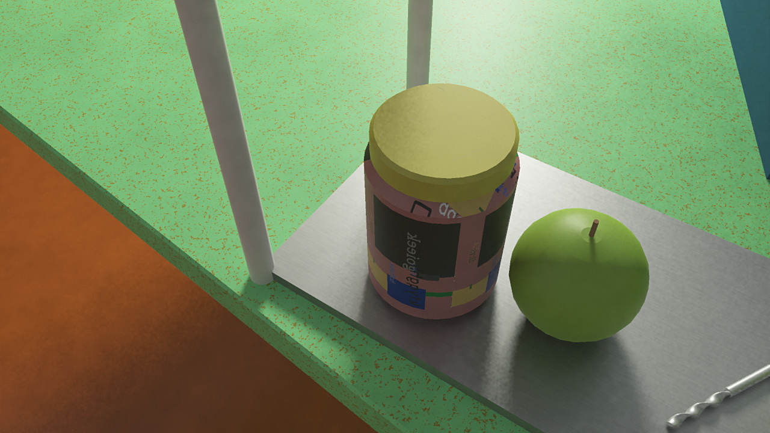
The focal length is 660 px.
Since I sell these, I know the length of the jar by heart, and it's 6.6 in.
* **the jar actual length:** 6.6 in
